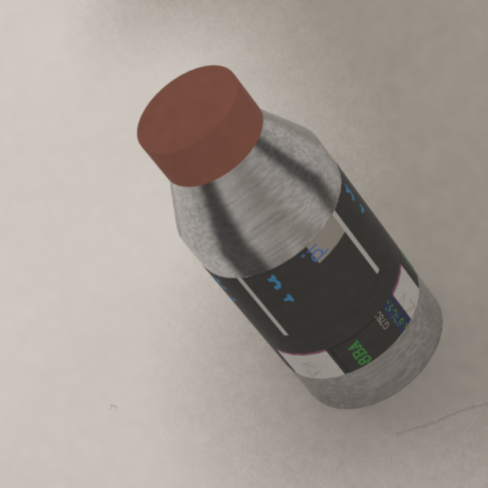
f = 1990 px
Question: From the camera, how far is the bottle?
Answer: 51 centimetres

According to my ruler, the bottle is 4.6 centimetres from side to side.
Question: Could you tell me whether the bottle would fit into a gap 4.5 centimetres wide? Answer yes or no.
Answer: No

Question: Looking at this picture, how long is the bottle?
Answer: 11.3 centimetres

